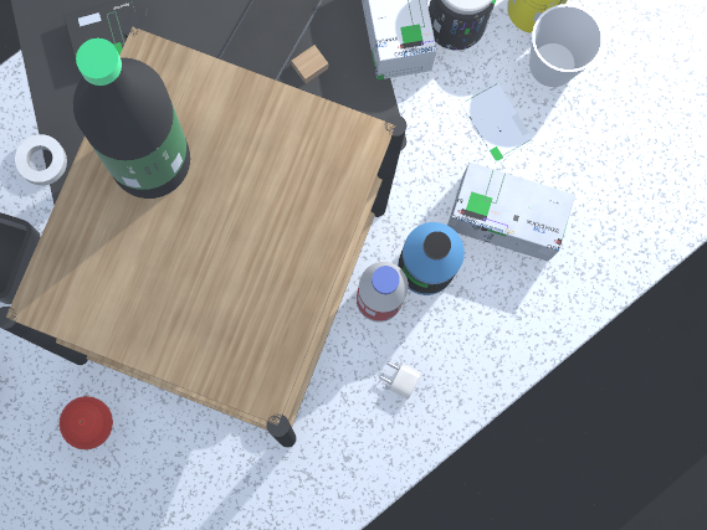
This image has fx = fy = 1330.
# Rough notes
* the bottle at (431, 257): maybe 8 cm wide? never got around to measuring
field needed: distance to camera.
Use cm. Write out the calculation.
Actual size ≈ 6.5 cm
Endpoints: (405, 243), (455, 273)
Size in the image = √((455 − 405)² + (273 − 243)²) = 58 px
Depth = focal length × actual size / size in the image = 1330 × 6.5 / 58 = 149.1 cm
